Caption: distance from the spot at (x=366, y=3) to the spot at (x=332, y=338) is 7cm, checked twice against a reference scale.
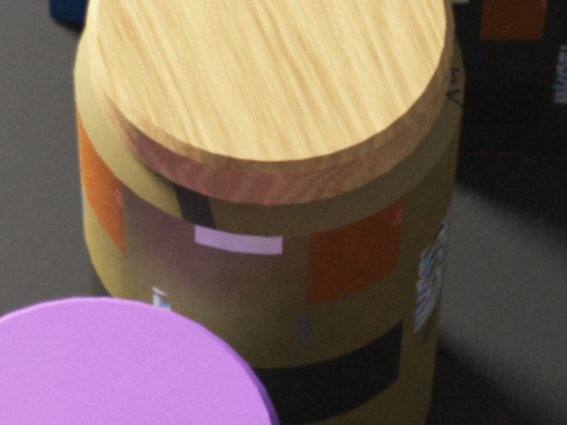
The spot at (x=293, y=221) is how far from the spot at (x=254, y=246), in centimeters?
1
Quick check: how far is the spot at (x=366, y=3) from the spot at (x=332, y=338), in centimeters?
7
